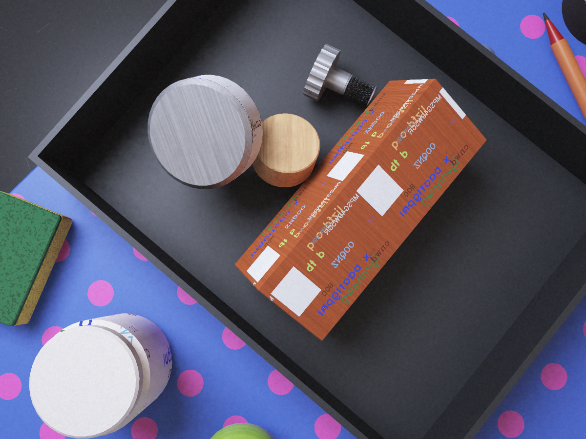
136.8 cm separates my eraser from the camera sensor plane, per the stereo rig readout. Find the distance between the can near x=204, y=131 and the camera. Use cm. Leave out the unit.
44
